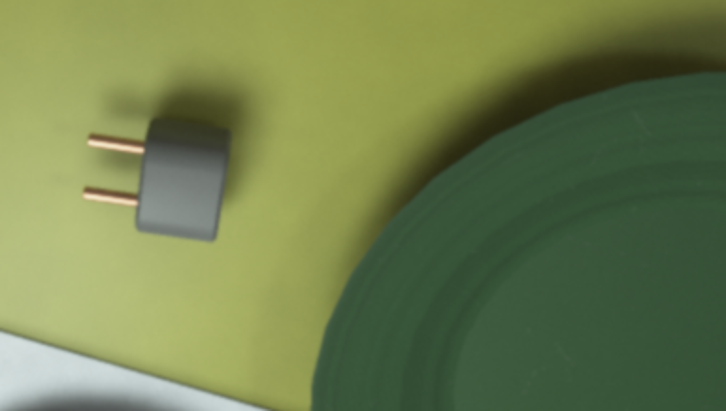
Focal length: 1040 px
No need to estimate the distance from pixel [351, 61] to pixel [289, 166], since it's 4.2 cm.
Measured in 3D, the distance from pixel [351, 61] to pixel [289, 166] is 4.2 cm.
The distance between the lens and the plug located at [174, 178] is 32.1 cm.
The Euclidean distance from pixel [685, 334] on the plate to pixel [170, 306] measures 18.2 cm.
